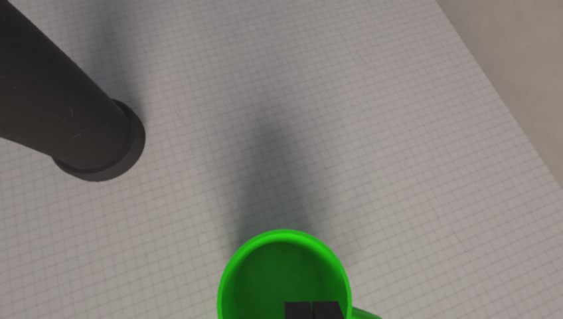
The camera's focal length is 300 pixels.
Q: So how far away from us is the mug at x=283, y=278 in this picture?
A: approximately 0.291 metres
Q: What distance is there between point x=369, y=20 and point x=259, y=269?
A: approximately 0.341 metres
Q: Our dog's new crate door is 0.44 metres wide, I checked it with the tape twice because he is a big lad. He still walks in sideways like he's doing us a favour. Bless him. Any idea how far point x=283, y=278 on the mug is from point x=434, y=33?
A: approximately 0.363 metres
